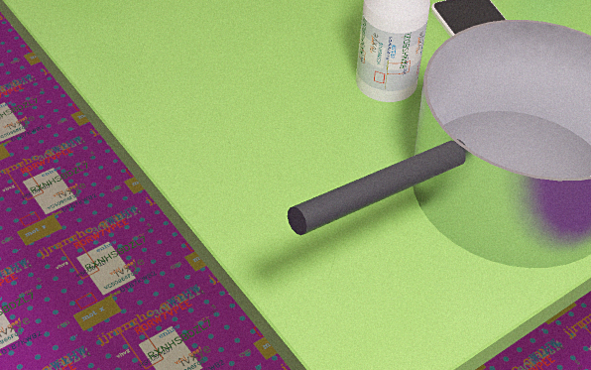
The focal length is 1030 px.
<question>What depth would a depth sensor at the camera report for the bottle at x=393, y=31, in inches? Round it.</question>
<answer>38 inches</answer>
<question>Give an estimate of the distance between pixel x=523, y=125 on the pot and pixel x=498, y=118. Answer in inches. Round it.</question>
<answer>1 inch</answer>
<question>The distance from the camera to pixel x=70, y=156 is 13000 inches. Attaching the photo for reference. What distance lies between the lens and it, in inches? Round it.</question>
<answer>That 13000 inches doesn't fit this picture. I'd estimate 85 inches.</answer>
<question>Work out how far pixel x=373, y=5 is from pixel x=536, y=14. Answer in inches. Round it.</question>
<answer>10 inches</answer>
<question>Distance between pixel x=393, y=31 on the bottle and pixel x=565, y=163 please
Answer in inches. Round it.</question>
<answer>8 inches</answer>
